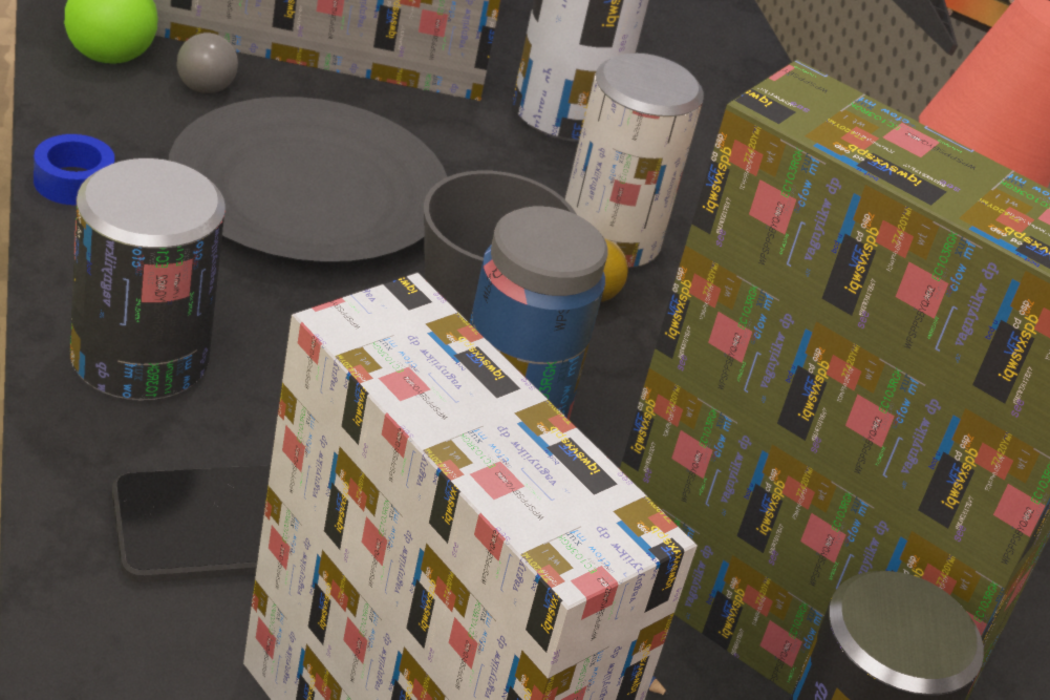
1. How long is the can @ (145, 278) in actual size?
approx. 126 mm
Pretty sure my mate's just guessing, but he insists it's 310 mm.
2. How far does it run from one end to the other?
approx. 126 mm
